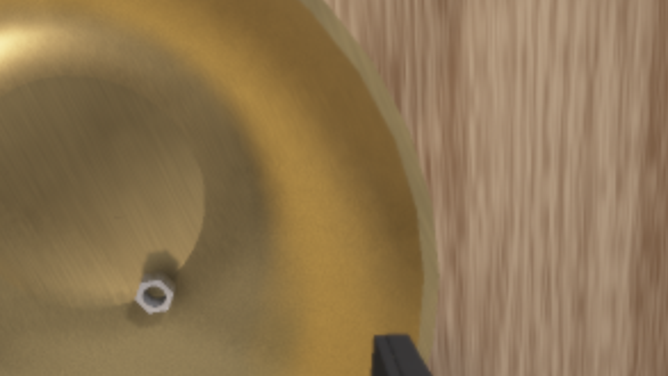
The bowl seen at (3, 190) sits 17 centimetres from the camera.
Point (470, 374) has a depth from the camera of 21.1 centimetres.
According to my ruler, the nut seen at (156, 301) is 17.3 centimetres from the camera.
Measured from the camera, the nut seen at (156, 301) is 17.3 centimetres away.
